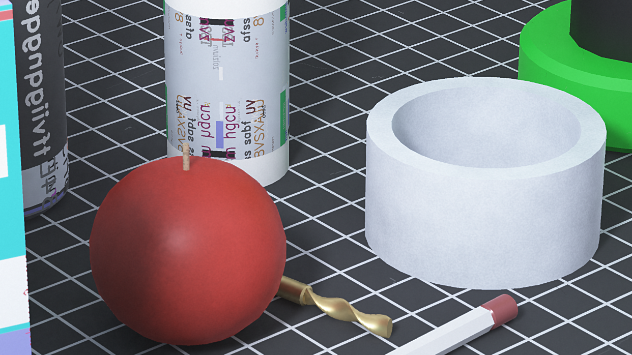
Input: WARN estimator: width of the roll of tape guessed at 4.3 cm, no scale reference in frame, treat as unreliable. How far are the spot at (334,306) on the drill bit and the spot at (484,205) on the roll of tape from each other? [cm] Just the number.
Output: 7
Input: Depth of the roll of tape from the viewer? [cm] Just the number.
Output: 91.2
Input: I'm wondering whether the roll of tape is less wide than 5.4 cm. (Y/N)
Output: N
